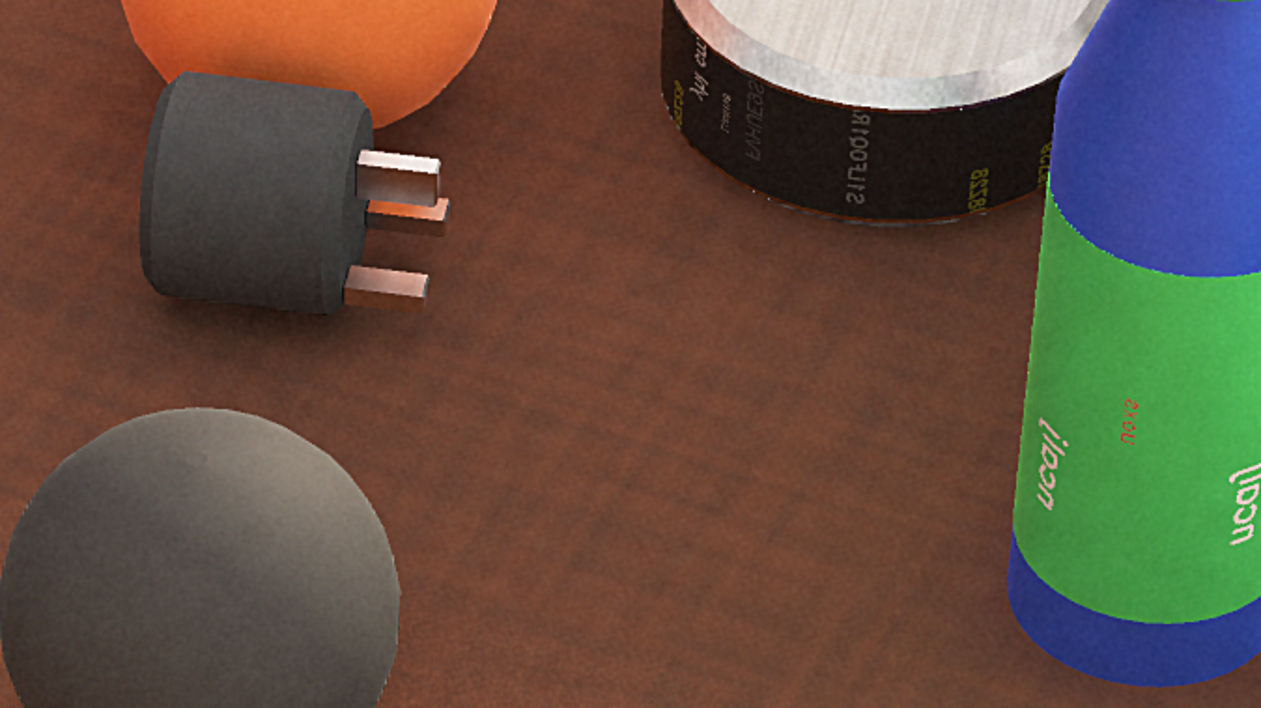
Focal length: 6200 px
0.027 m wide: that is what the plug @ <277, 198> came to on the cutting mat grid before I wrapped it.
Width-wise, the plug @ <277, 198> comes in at 0.027 m.
